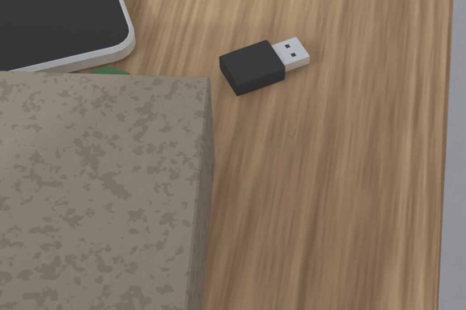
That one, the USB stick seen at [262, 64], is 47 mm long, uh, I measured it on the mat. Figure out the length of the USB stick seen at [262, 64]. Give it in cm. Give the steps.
Real size ≈ 4.7 cm (your figure)
No estimate is needed, so the answer is 4.7 cm.
